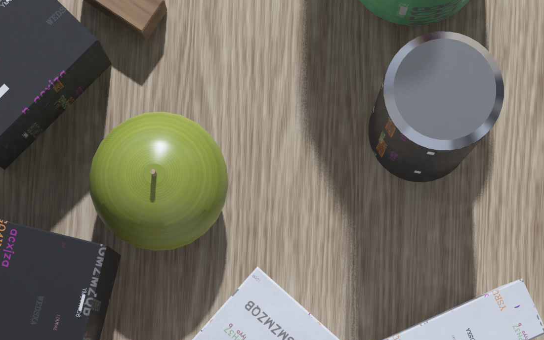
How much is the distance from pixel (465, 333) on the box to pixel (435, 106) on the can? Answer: approximately 0.115 meters
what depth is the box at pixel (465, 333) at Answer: approximately 0.766 meters
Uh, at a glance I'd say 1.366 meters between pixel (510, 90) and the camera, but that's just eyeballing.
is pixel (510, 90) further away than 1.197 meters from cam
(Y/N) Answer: N
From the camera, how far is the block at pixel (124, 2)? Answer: approximately 0.837 meters
